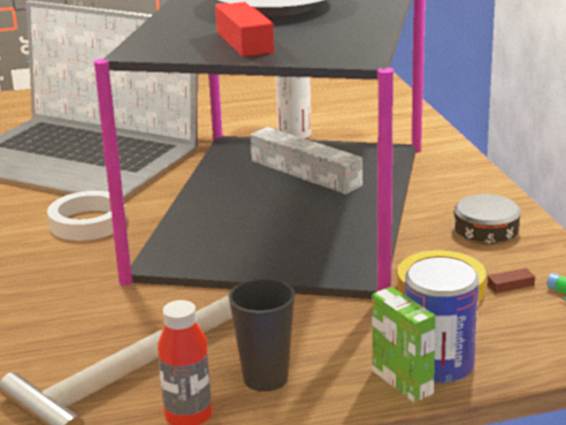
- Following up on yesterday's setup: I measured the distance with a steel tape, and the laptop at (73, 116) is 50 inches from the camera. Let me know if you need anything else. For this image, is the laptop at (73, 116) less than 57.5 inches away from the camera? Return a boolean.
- True
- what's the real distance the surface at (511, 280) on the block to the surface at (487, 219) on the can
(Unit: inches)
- 3.4 inches.
